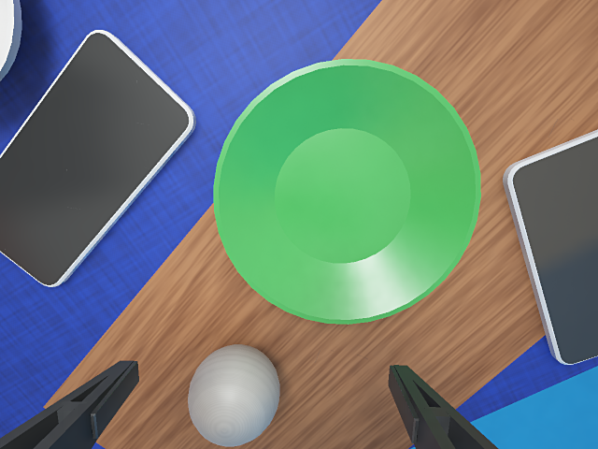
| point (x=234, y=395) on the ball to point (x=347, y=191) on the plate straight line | 13.4 centimeters |
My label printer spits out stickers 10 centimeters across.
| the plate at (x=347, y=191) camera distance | 19.9 centimeters |
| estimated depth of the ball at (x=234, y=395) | 17.9 centimeters |
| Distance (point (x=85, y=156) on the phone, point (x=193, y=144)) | 6.4 centimeters |
